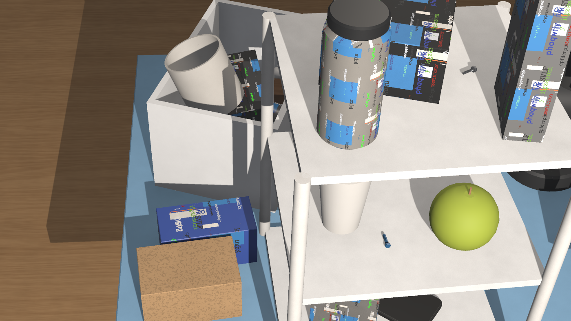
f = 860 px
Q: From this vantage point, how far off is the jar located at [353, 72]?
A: 79.9 centimetres.
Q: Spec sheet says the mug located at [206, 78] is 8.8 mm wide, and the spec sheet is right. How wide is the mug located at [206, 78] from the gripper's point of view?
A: I think there's been a mix-up: it looks like 8.8 centimetres, not 8.8 mm.
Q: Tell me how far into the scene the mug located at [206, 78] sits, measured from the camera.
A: 126.7 centimetres.
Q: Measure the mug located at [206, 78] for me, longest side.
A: 12.9 centimetres.
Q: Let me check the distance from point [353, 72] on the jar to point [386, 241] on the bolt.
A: 29.7 centimetres.
